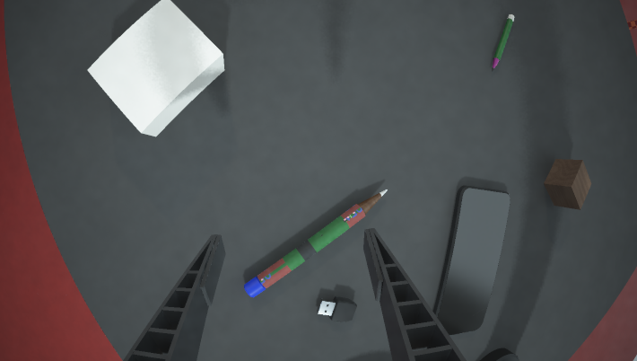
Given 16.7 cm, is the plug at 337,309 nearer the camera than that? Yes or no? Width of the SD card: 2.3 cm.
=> No.
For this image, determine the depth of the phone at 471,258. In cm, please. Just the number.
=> 26.8
